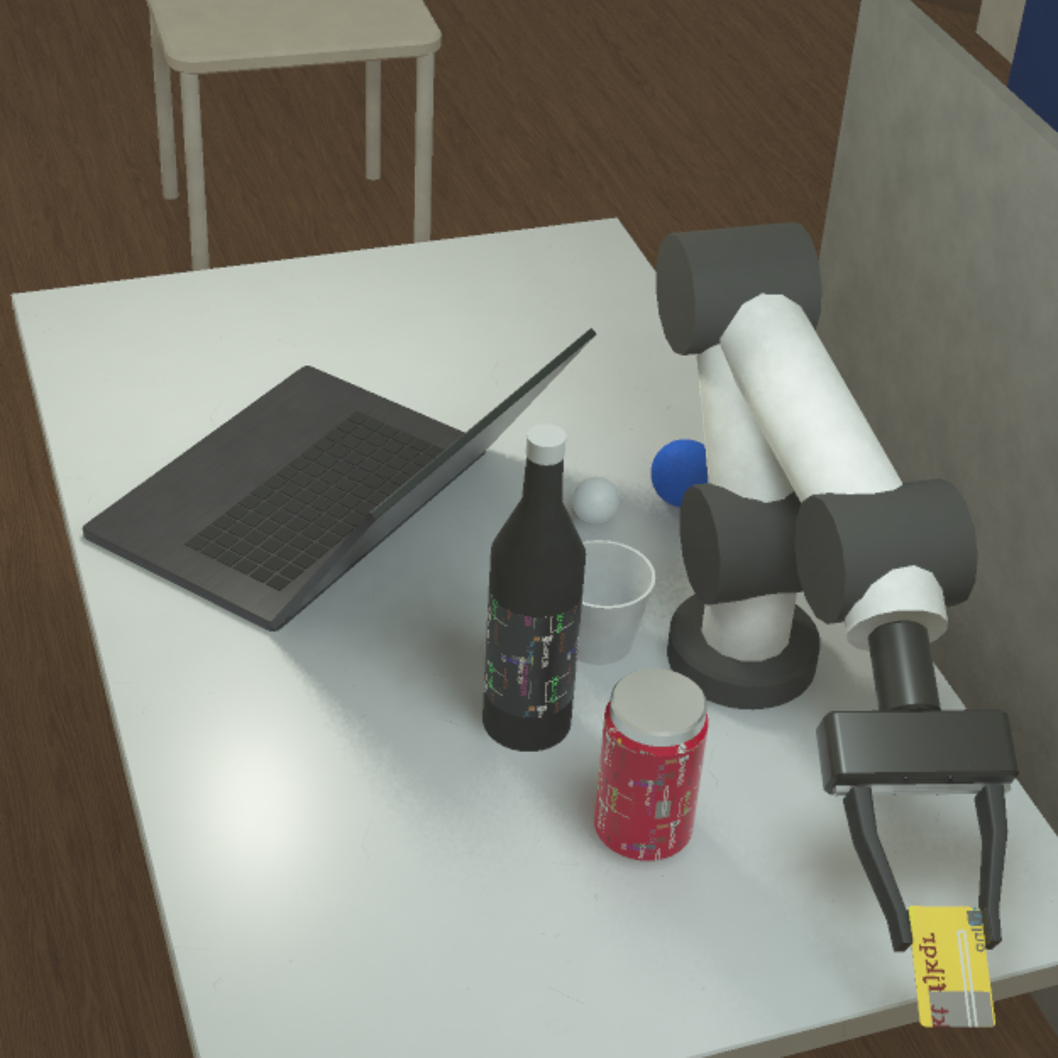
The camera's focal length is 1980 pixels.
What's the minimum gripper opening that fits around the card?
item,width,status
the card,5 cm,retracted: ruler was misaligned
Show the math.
Distance from the camera ≈ 139.7 cm
Edges: (914, 970), (986, 962)
Span in pixels = √((986 − 914)² + (970 − 962)²) = 72 px
Real span = distance from the camera × span in pixels ÷ focal length = 139.7 × 72 ÷ 1980 = 5.1 cm
